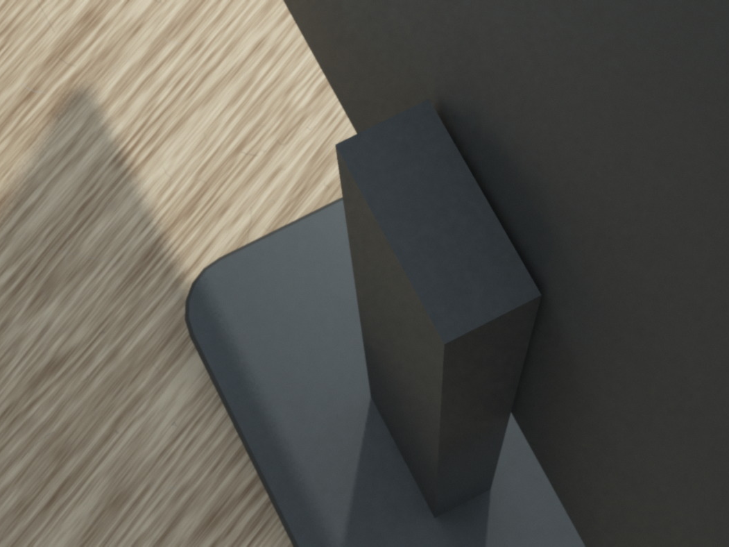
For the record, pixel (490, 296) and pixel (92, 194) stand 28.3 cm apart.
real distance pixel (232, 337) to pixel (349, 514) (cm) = 7.1
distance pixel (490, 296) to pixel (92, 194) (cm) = 28.3
